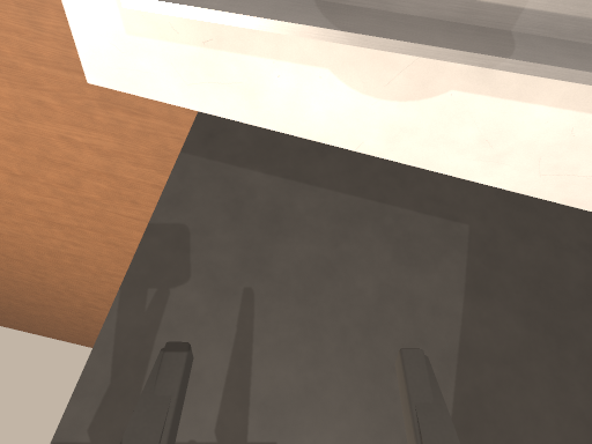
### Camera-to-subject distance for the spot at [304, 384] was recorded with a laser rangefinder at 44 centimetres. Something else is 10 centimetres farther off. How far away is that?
54 centimetres

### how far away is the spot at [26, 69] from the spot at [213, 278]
Approx. 93.5 centimetres

